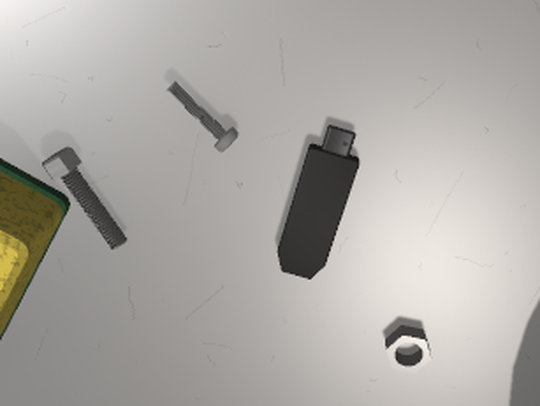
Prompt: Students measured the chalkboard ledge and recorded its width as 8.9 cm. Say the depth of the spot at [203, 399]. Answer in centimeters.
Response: 26.1 cm

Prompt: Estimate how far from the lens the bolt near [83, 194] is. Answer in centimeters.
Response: 23 cm

